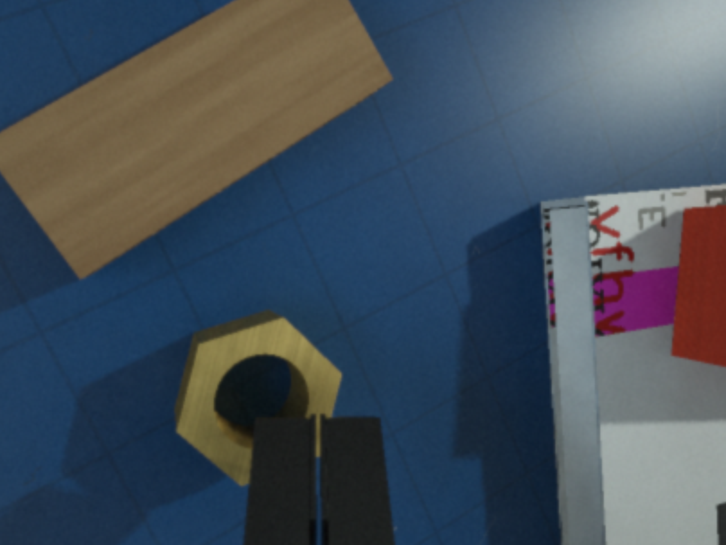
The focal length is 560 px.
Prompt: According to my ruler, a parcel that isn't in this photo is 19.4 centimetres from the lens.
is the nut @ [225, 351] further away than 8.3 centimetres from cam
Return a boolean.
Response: true

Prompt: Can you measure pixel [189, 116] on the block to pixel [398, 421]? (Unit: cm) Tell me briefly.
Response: The distance from pixel [189, 116] on the block to pixel [398, 421] is 9.2 centimetres.

